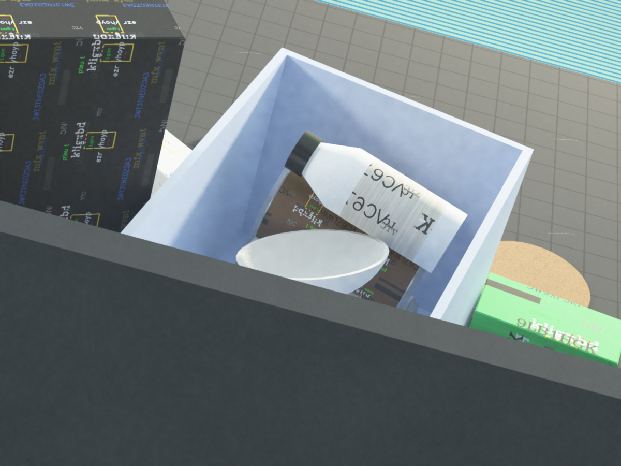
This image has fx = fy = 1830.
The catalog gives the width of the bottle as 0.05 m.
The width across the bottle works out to 0.05 m.
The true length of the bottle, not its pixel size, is 0.13 m.
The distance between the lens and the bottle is 1.33 m.
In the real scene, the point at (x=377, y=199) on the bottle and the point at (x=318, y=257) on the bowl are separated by 0.07 m, point to point.
